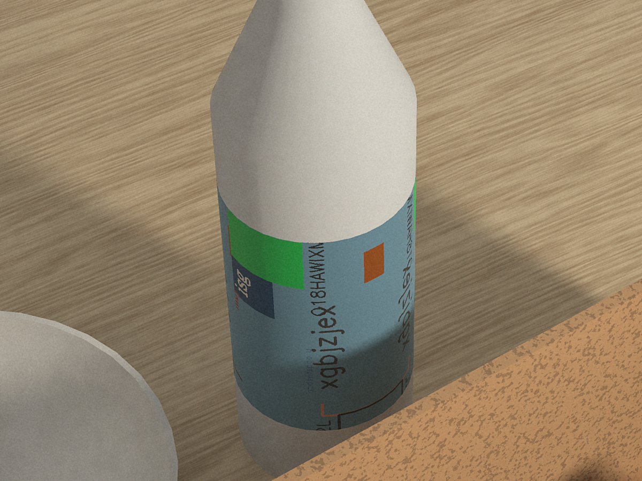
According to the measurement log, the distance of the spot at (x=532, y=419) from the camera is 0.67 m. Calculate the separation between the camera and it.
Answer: 0.67 m
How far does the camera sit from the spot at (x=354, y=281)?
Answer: 0.66 m
